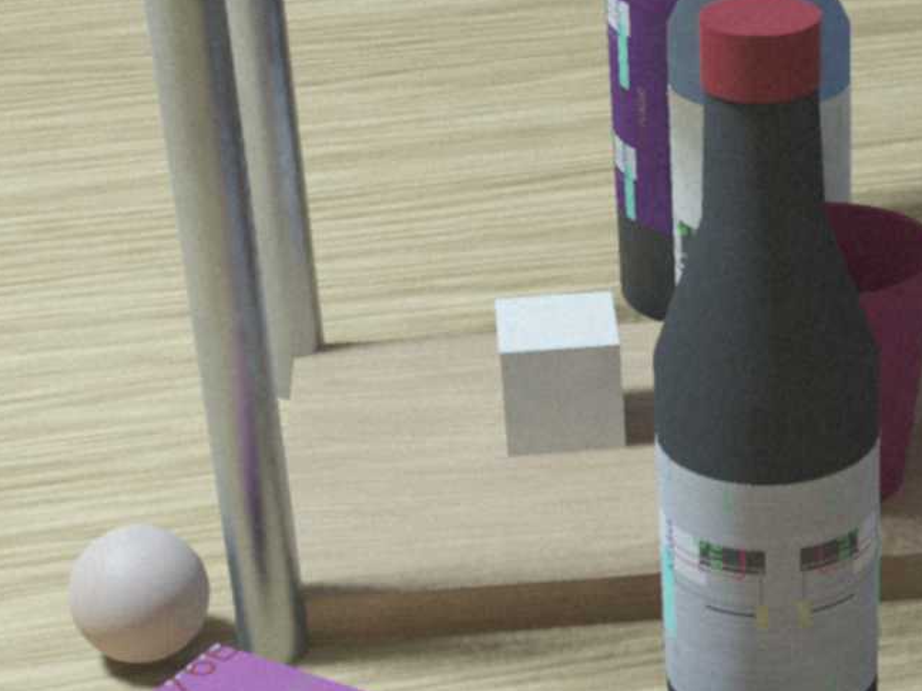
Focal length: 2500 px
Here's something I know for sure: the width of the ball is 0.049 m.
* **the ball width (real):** 0.049 m
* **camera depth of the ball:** 0.895 m
